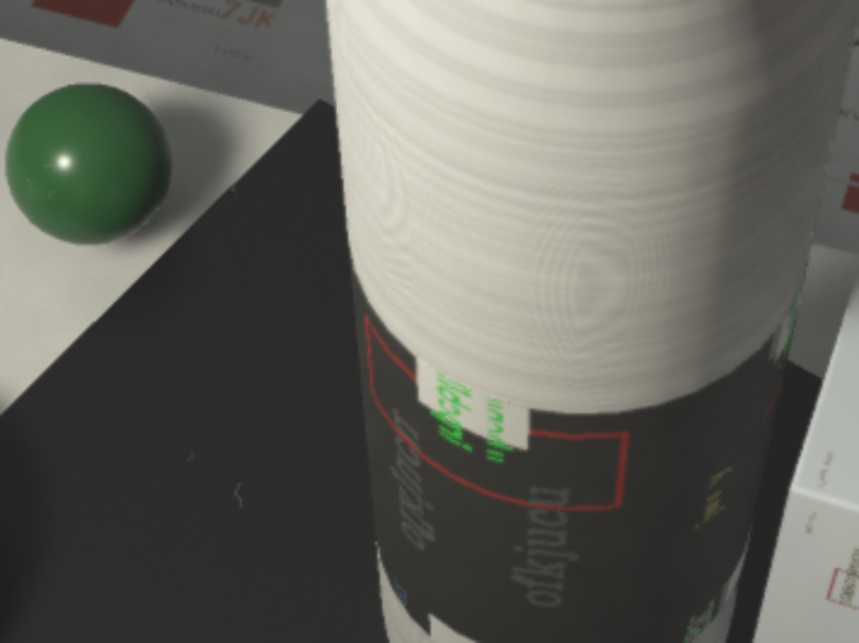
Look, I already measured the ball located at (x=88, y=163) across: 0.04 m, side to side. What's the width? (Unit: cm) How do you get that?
Actual size = 4.0 cm (given)
There's nothing to calculate: the width is 4.0 cm.
